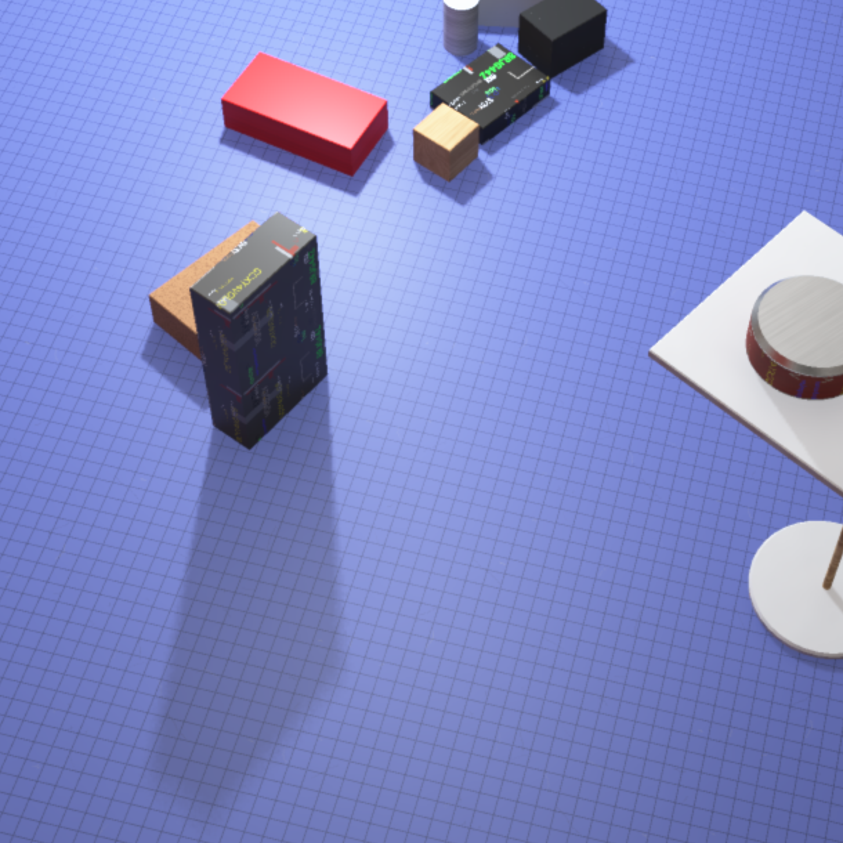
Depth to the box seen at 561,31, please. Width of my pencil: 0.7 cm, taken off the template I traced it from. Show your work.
Actual size ≈ 8.9 cm
Endpoints: (522, 53), (603, 6)
Size in pixels = √((603 − 522)² + (53 − 6)²) = 94 px
Focal length ≈ 1820 px
Distance = focal length × actual size ÷ size in pixels = 1820 × 8.9 ÷ 94 = 172.3 cm
